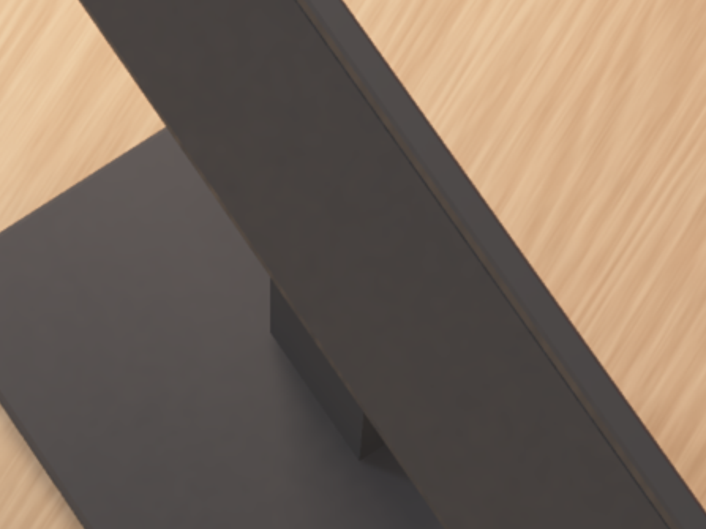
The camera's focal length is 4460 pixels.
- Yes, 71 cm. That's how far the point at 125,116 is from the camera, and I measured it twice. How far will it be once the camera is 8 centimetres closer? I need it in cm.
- It works out to 63 centimetres.
